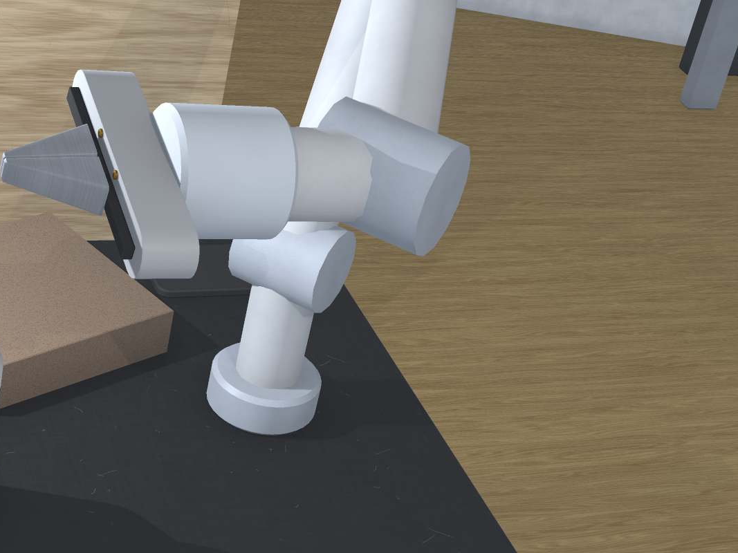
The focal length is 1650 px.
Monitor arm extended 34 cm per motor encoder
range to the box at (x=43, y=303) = 134 cm
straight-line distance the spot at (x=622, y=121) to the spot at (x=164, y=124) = 278 cm
